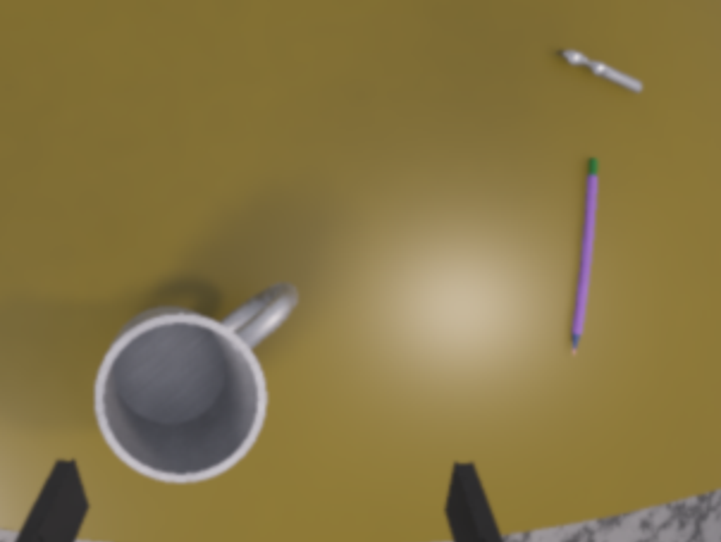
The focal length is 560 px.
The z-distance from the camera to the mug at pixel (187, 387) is 27.8 cm.
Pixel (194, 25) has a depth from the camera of 28.8 cm.
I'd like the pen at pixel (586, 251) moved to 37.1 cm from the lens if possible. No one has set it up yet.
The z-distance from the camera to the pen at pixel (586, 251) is 38.3 cm.
